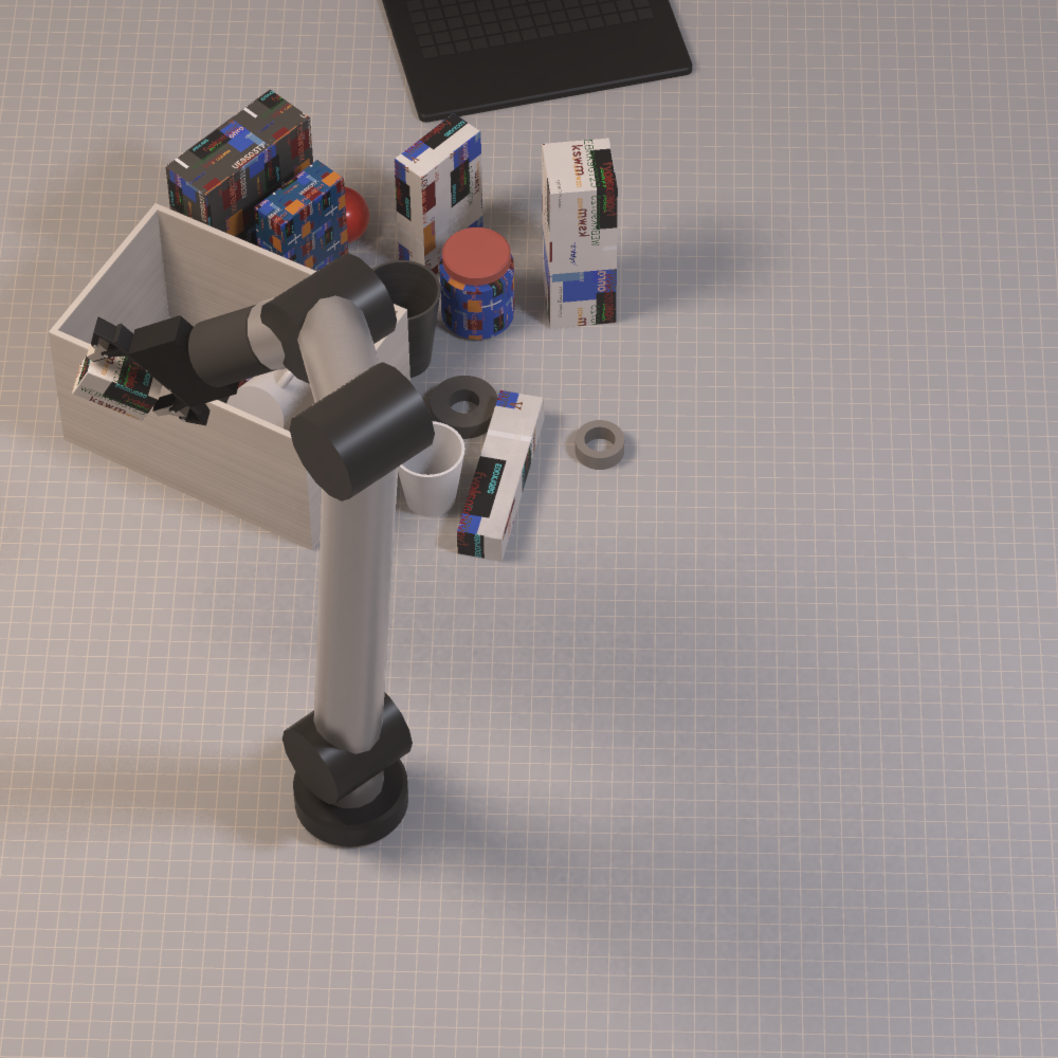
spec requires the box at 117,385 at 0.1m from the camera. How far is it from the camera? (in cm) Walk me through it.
Physical size ≈ 5.2 cm
Opposite edges: (109, 407), (128, 358)
Size in pixels = √((128 − 109)² + (407 − 358)²) = 53 px
Focal length ≈ 4350 px
Distance = focal length × physical size ÷ size in pixels = 4350 × 5.2 ÷ 53 = 426.8 cm
